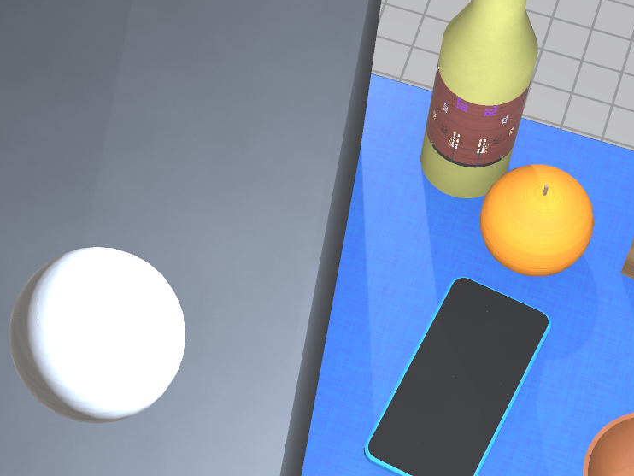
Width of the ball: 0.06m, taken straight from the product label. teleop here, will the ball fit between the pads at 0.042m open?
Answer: Nope.
